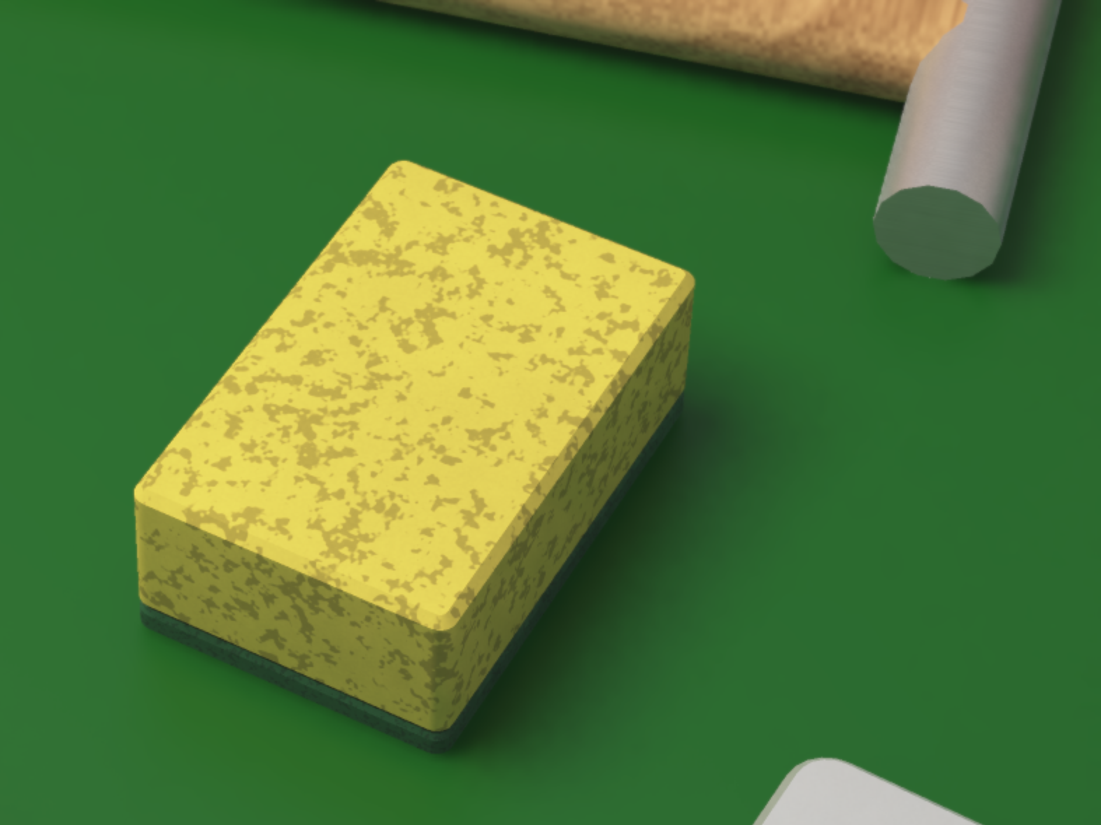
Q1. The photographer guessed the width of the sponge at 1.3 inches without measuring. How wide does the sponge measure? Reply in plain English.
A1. Edge to edge, the sponge spans 3 inches.

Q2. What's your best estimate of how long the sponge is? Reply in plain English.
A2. The longest visible dimension of the sponge is 4.4 inches.

